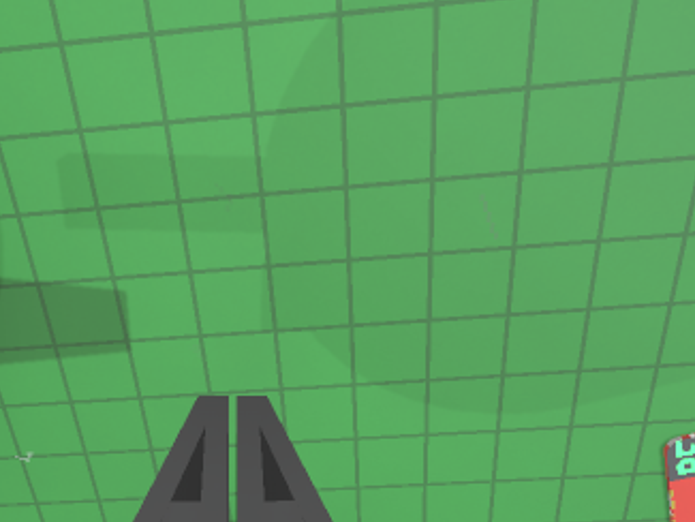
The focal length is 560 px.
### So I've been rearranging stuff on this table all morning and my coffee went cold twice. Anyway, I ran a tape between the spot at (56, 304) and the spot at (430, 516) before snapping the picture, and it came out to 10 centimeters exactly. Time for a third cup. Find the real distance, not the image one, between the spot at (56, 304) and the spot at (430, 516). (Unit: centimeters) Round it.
10 centimeters

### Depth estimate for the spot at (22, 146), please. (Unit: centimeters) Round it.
9 centimeters

